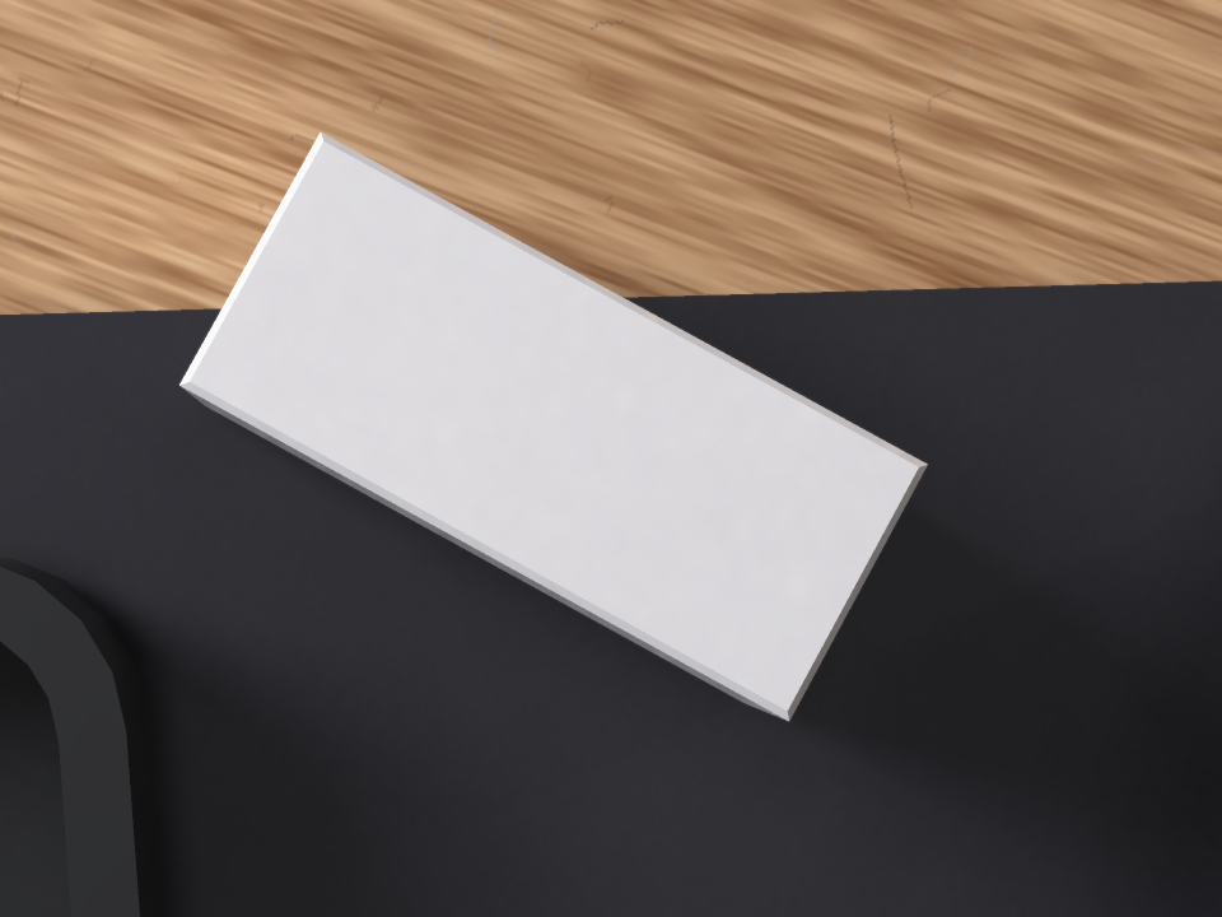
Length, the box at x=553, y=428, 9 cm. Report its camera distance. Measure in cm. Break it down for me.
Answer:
Actual size = 9.0 cm (as stated)
Opposite edges: (248, 262), (857, 595)
Size in pixels = √((857 − 248)² + (595 − 262)²) = 694 px
Focal length ≈ 2160 px
Distance = focal length × actual size ÷ size in pixels = 2160 × 9.0 ÷ 694 = 28.0 cm
